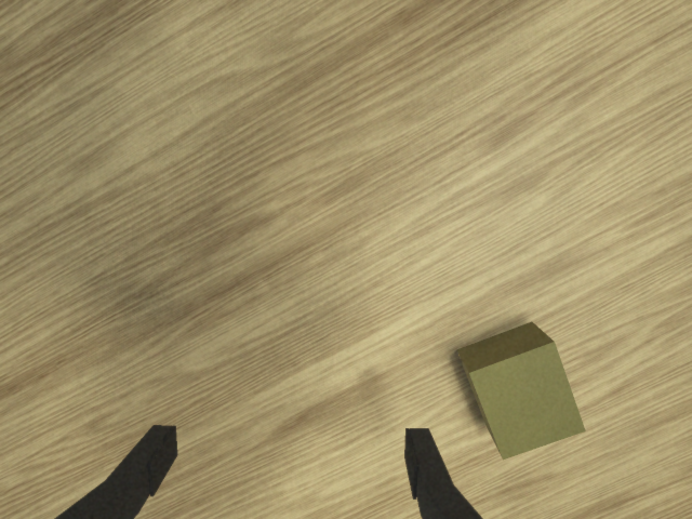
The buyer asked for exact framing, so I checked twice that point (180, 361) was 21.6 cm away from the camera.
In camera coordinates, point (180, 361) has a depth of 21.6 cm.
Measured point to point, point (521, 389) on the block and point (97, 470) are 20.1 cm apart.
